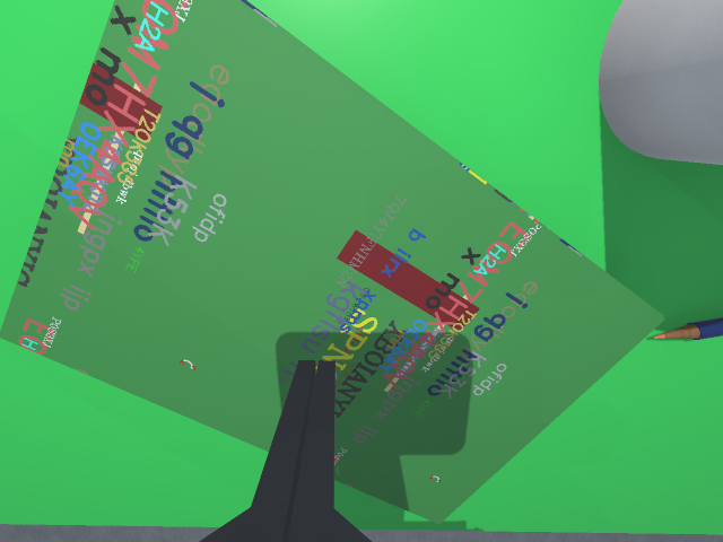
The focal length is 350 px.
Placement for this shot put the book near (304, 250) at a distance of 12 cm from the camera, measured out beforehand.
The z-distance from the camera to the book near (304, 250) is 12 cm.
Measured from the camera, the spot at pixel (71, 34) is 11.7 cm away.
